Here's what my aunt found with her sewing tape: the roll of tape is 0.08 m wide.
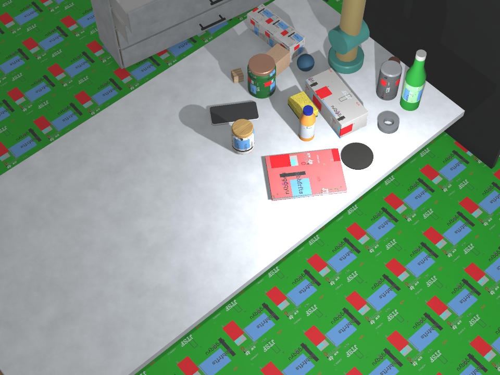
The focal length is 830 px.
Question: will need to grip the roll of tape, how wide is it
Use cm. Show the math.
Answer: Actual size = 8.0 cm (from the question)
So the width is 8.0 cm.
